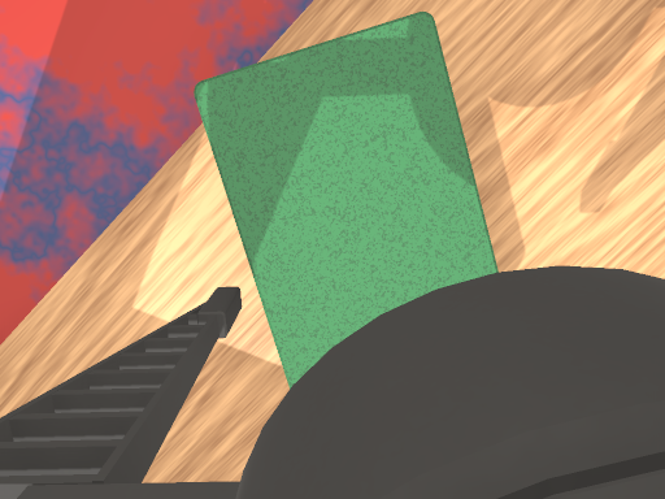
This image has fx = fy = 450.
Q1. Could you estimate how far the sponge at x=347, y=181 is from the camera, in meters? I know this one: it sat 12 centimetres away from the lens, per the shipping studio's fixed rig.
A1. The stated value is 0.12 m.

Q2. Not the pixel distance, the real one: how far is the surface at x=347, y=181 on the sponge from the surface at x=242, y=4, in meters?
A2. It comes to 0.073 m.

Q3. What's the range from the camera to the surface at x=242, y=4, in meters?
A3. The camera is 0.144 m from the surface at x=242, y=4.

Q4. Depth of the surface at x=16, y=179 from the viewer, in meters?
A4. 0.151 m from the camera.

